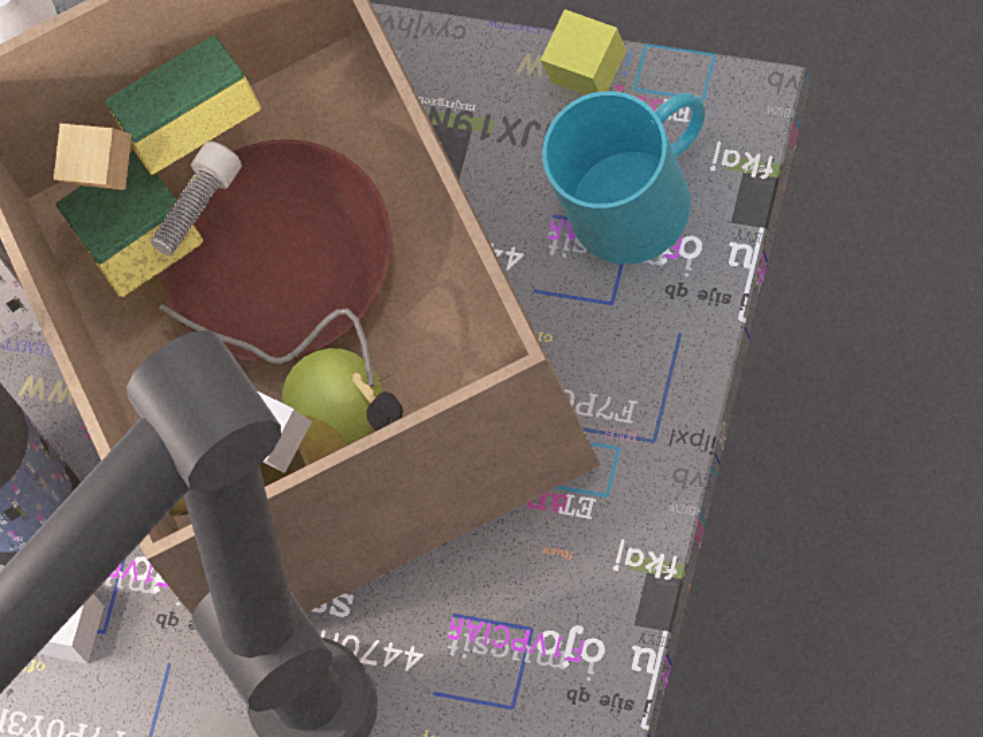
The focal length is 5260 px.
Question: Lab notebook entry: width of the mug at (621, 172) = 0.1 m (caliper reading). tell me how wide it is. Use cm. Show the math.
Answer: Real span ~ 10.0 cm (as stated)
So the width is 10.0 cm.
